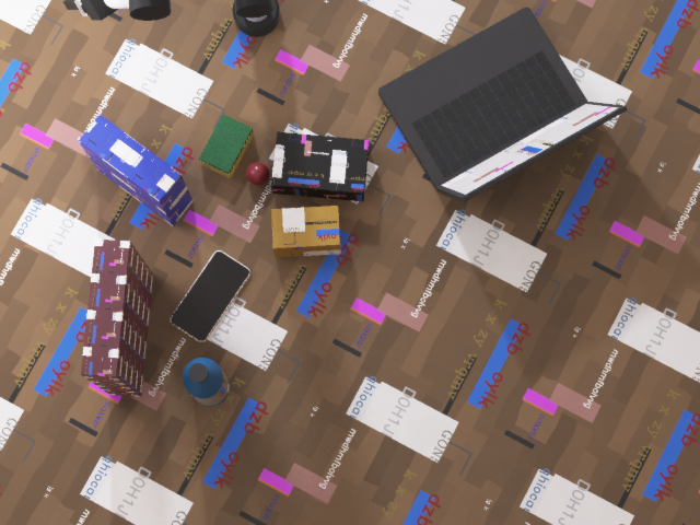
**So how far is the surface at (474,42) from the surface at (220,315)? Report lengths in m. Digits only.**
0.7

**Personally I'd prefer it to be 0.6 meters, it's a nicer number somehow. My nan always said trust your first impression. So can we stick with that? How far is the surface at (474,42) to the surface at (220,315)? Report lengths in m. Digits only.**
0.7

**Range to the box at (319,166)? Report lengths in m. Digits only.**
2.7

